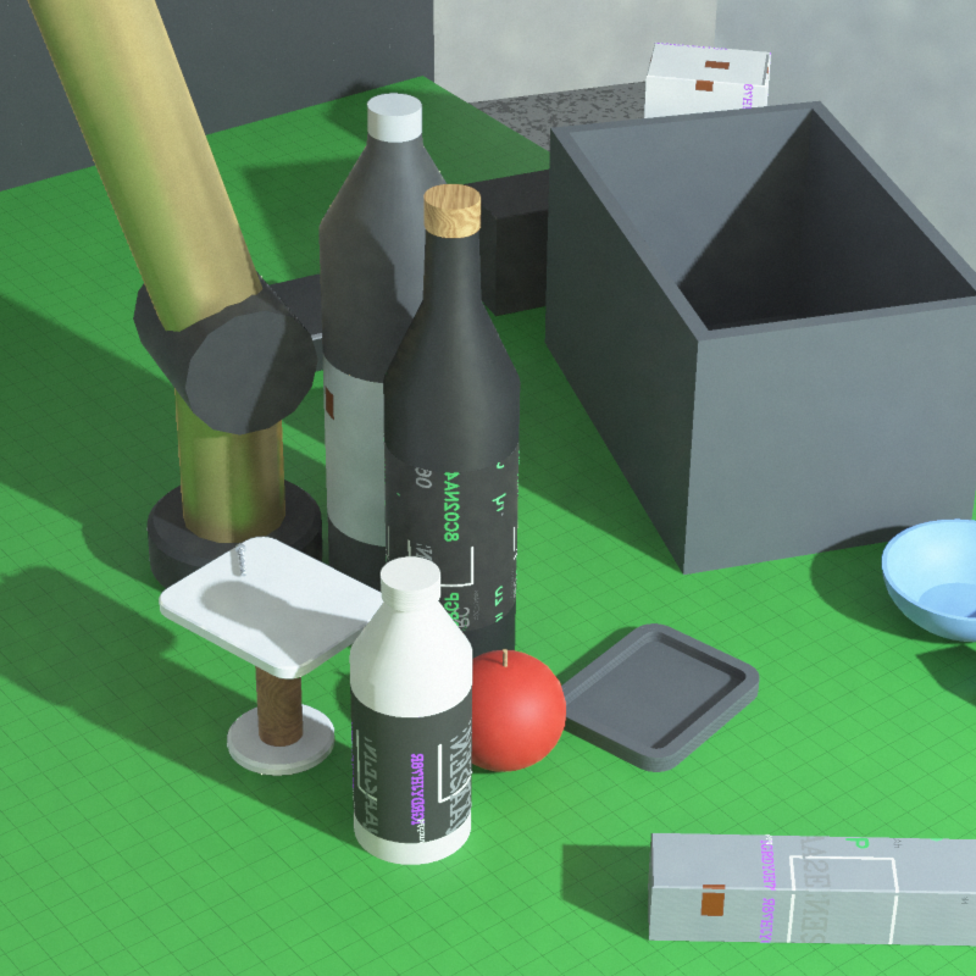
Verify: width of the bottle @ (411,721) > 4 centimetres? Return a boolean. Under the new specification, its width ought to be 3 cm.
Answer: true
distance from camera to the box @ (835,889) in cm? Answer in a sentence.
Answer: The box @ (835,889) is at a depth of 129 centimetres.
